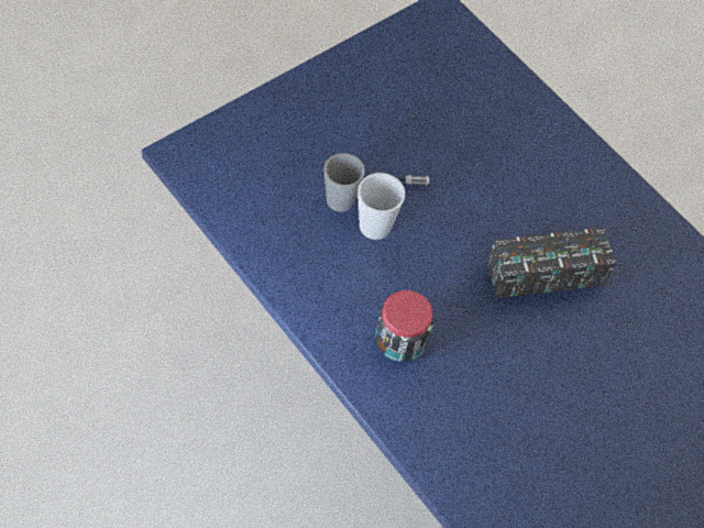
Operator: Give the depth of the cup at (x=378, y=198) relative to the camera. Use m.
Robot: 2.04 m
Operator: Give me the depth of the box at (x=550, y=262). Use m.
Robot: 1.96 m
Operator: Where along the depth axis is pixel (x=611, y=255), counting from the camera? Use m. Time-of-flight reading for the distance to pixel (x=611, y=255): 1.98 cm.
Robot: 1.98 cm can't be right. It looks like about 1.98 m.
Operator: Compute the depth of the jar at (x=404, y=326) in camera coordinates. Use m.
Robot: 1.85 m
